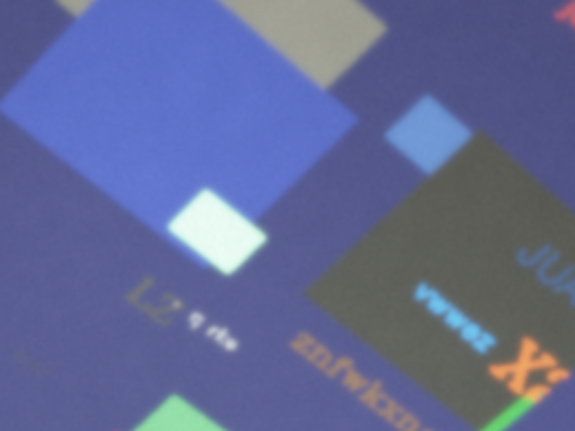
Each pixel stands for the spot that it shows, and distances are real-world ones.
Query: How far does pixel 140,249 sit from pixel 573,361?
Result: 3.5 centimeters.
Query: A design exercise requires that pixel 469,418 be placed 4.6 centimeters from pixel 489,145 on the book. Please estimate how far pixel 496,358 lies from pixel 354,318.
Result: 1.2 centimeters.
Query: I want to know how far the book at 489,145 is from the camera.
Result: 10.4 centimeters.
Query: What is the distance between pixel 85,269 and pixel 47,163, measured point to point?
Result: 0.9 centimeters.
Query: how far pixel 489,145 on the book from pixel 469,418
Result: 2.5 centimeters.
